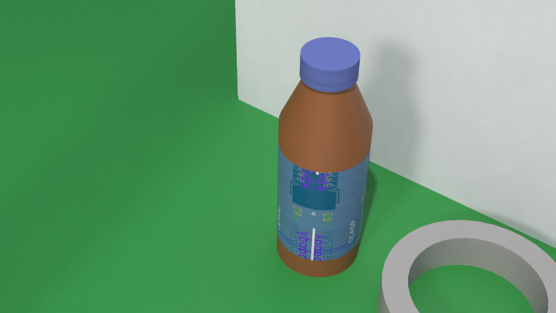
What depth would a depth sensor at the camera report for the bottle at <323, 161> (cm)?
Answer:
39.1 cm
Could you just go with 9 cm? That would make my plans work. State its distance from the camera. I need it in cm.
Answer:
39.1 cm
